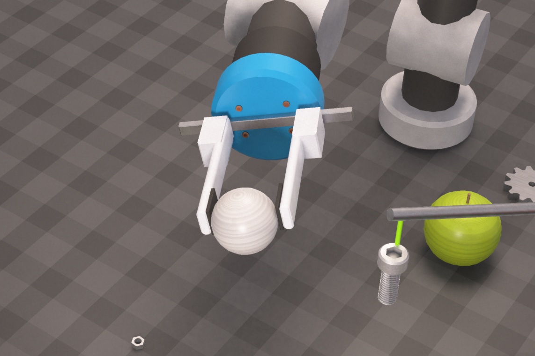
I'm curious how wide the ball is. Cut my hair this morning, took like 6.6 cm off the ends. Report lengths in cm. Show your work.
Distance from the camera ~ 77.0 cm
Opposite edges: (212, 228), (276, 214)
Span in pixels = sqrt((276 - 212)**2 + (228 - 214)**2) = 66 px
Focal length ~ 1230 px
Real span = distance from the camera * span in pixels / focal length = 77.0 * 66 / 1230 = 4.1 cm
